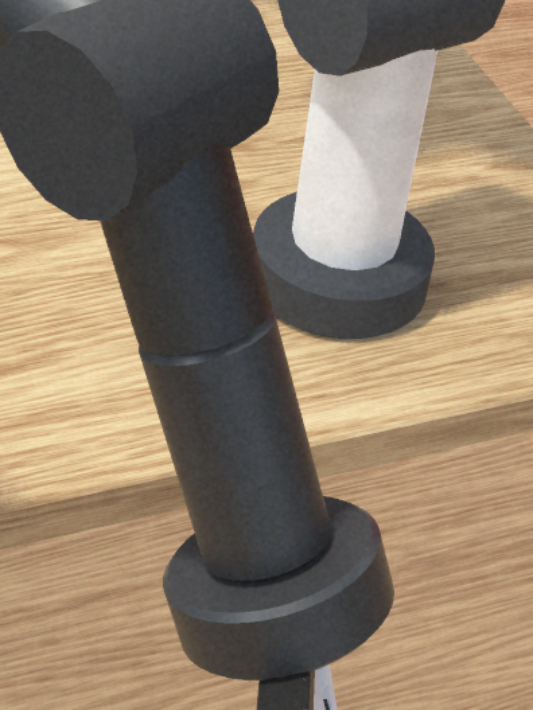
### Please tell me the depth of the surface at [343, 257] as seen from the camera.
Approximately 36 inches.

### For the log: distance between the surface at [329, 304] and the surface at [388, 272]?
Approximately 1.6 inches.

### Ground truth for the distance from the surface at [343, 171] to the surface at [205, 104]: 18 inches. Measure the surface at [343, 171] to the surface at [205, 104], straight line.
18 inches.

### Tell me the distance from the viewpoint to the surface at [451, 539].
Approximately 78.2 inches.

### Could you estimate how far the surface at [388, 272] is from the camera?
Approximately 36.9 inches.

